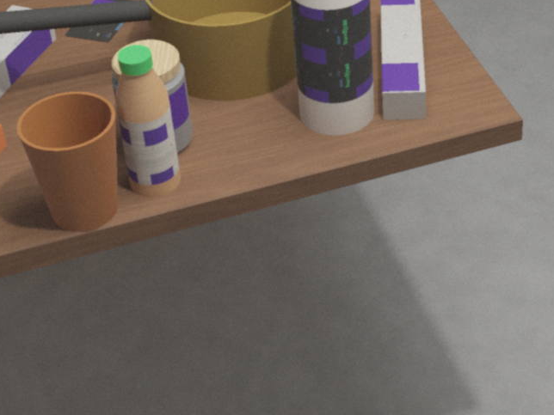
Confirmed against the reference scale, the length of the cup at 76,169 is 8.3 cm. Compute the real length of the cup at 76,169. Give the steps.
Physical span ≈ 8.3 cm (from the question)
There's nothing to calculate: the length is 8.3 cm.
